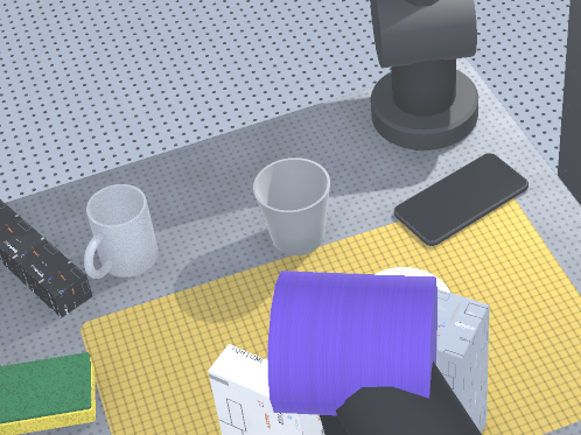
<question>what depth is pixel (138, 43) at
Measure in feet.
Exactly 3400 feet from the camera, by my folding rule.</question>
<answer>I think there's been a mix-up: it looks like 10.8 feet, not 3400 feet.</answer>
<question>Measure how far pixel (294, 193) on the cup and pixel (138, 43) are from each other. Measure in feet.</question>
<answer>6.1 feet</answer>
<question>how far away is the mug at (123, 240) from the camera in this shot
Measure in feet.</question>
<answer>4.9 feet</answer>
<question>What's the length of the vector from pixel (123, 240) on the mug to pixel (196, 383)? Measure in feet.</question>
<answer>0.6 feet</answer>
